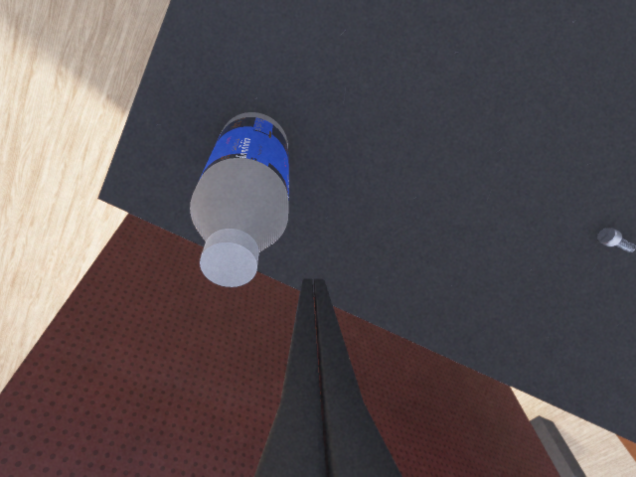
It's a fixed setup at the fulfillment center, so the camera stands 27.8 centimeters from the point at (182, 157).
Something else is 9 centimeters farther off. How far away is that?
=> 36.8 centimeters
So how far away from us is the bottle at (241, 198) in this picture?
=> About 17.3 centimeters
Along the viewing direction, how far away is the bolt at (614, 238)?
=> About 33.3 centimeters
